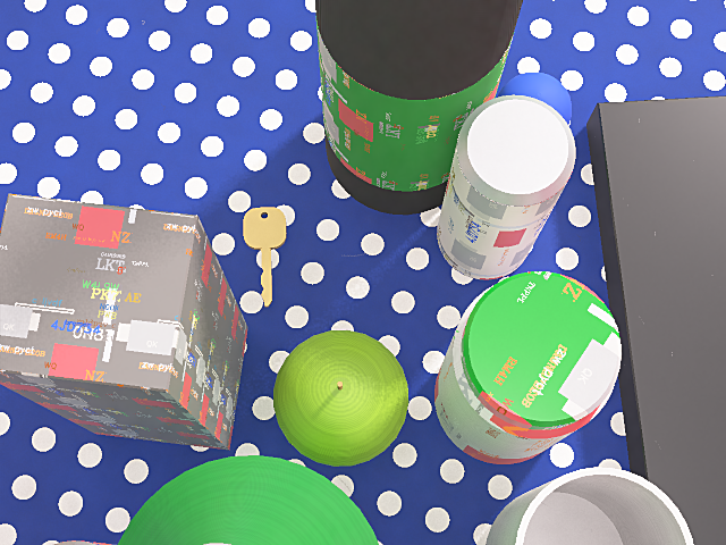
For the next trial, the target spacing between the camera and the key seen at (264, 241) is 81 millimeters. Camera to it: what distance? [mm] 603
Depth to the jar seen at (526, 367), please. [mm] 446
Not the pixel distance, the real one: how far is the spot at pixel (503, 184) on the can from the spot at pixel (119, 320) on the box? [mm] 179
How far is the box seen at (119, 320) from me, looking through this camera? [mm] 393
